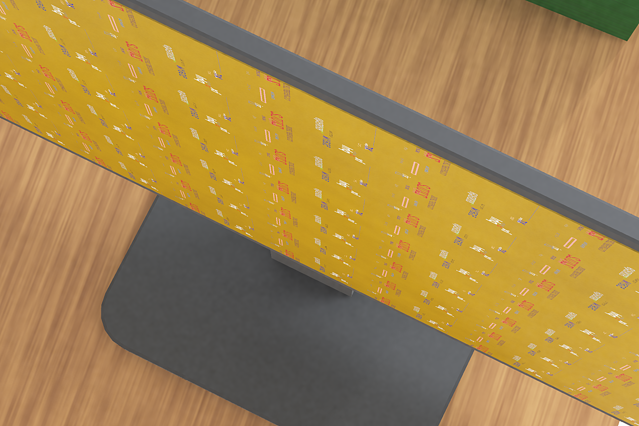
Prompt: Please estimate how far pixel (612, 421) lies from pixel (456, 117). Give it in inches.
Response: Roughly 8.4 inches.

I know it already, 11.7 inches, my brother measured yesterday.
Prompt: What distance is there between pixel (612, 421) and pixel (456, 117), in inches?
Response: 11.7 inches.

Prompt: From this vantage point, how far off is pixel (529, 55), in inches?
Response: Roughly 54.6 inches.

